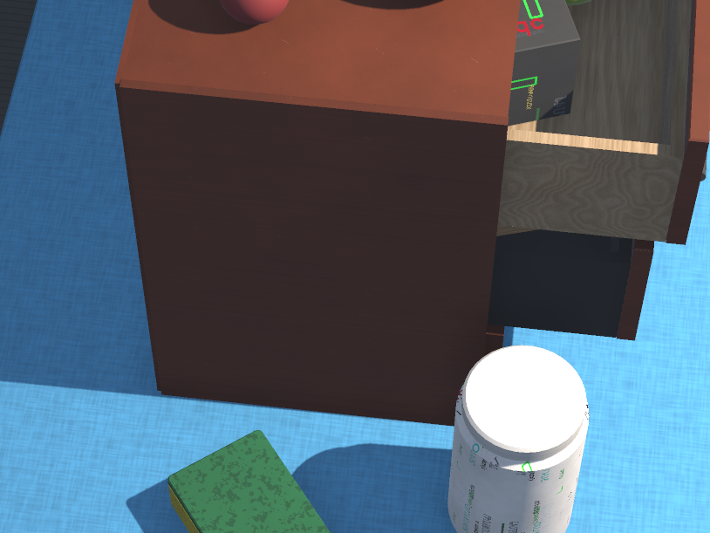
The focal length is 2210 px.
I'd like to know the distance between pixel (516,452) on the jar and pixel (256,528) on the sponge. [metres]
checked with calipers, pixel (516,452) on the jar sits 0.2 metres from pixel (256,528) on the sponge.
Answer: 0.2 metres.
